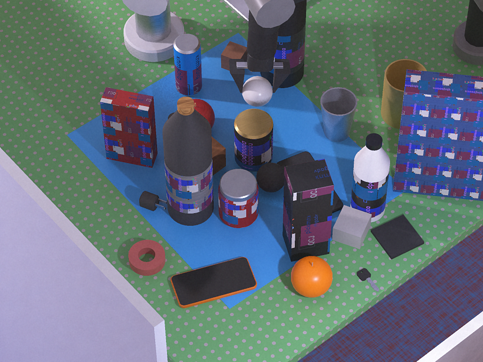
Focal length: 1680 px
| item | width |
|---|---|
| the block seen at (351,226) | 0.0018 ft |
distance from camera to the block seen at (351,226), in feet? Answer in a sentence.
It's 10.2 ft away.
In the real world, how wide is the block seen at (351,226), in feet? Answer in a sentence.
About 0.2 ft, going by the photo. Is 0.0018 ft a typo?
